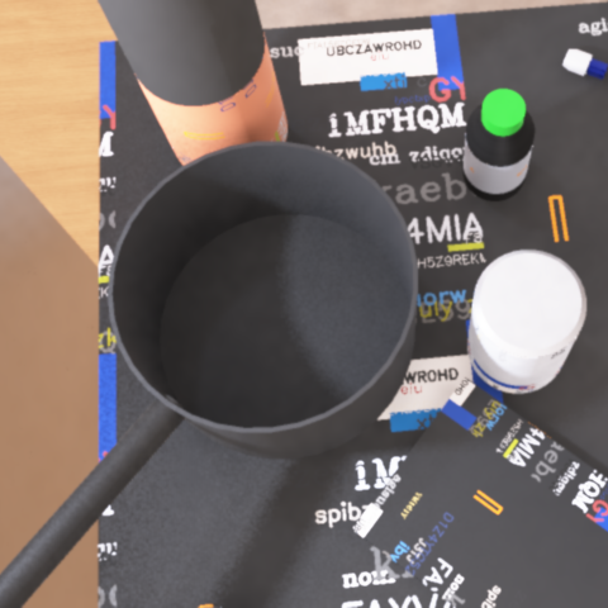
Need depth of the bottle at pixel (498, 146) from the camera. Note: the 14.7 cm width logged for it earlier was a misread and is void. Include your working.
Real span ≈ 4.9 cm
Edge pixels: (465, 141), (531, 148)
Span in pixels = √((531 − 465)² + (148 − 141)²) = 66 px
Focal length ≈ 1020 px
Distance from the camera = focal length × real span / span in pixels = 1020 × 4.9 / 66 = 75.7 cm
